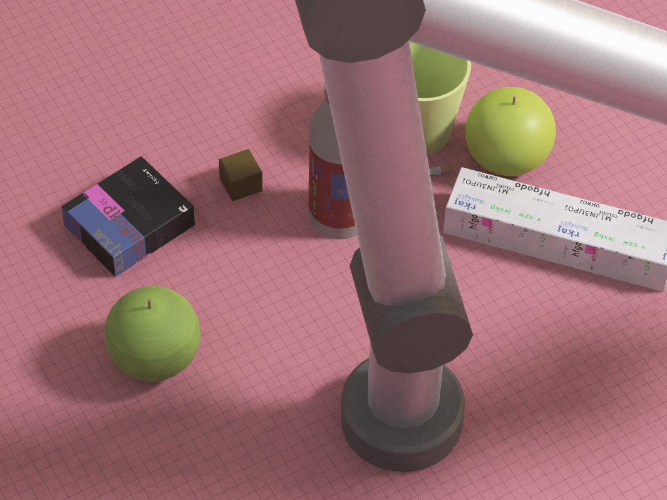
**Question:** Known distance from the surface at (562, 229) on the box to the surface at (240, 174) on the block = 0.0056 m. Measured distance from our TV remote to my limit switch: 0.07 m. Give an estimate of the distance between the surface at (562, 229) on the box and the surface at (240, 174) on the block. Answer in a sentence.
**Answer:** That 0.0056 m doesn't fit this picture. I'd estimate 0.27 m.

